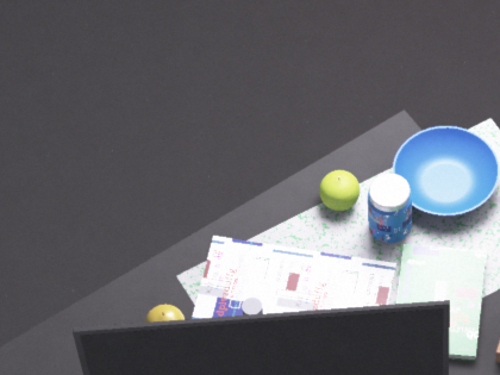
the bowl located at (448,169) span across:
15 centimetres
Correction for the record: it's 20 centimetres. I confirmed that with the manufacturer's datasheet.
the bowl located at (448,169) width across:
20 centimetres
